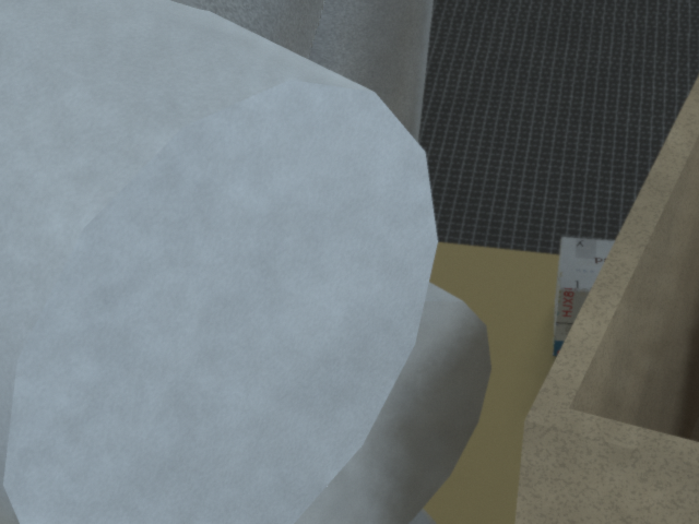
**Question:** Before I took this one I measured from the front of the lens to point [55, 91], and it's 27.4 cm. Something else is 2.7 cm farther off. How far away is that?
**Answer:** 30.1 cm

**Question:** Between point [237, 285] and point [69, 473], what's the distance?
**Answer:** 4.1 cm

